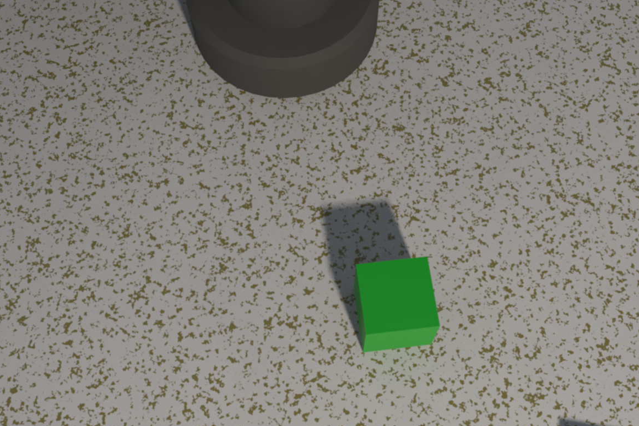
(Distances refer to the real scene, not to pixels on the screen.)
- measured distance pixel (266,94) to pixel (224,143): 0.034 m.
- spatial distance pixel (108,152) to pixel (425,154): 0.165 m.
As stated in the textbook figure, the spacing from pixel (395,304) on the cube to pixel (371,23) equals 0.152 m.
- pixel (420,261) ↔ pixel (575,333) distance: 0.085 m.
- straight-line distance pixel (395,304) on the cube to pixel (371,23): 0.152 m.
